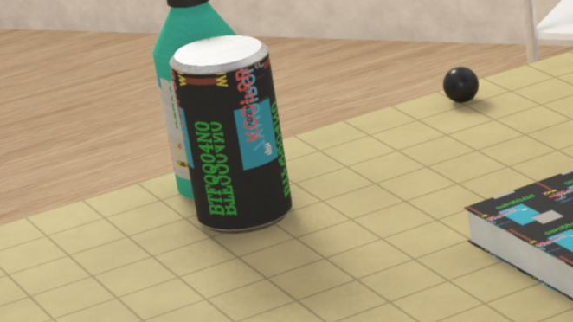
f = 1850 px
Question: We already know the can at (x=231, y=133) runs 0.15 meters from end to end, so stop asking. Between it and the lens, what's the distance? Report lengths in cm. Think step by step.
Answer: Real size ≈ 15.0 cm (given)
Opposite edges: (215, 37), (248, 232)
Size in the image = √((248 − 215)² + (232 − 37)²) = 198 px
Depth = focal length × real size ÷ size in the image = 1850 × 15.0 ÷ 198 = 140.2 cm
